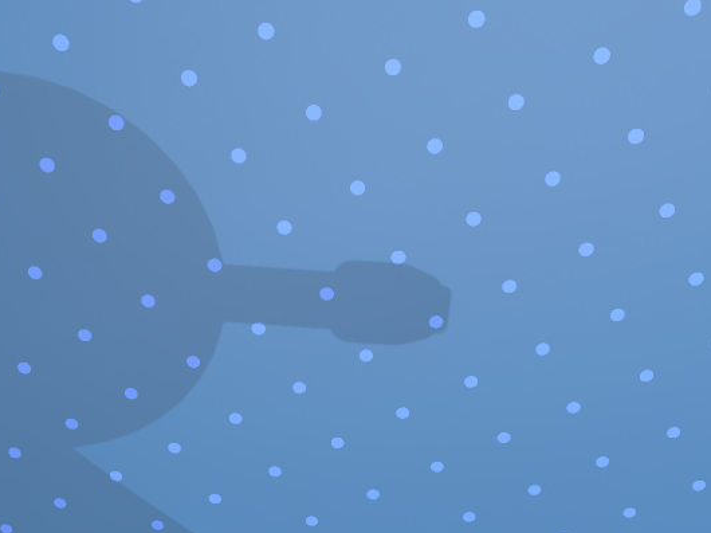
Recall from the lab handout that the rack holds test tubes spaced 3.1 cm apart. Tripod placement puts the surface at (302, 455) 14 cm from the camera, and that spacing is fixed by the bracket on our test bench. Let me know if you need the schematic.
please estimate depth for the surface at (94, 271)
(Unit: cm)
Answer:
12.6 cm
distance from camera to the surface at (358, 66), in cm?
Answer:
11.3 cm
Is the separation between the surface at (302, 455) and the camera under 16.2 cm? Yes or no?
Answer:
Yes
